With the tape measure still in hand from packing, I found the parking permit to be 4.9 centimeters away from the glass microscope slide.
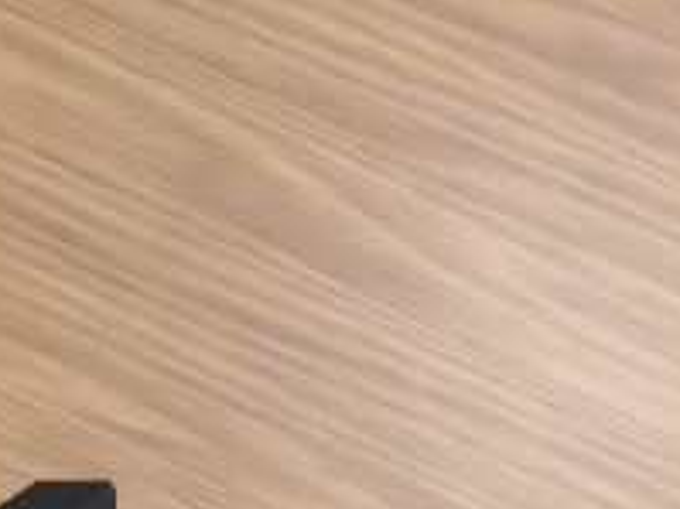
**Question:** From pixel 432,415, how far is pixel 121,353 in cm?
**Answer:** Looks like 6.7 centimeters.

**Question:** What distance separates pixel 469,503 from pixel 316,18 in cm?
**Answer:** Roughly 11 centimeters.

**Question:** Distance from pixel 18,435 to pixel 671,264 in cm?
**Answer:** Somewhere around 14.4 centimeters.

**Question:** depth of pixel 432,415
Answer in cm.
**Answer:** 28.3 centimeters or so.

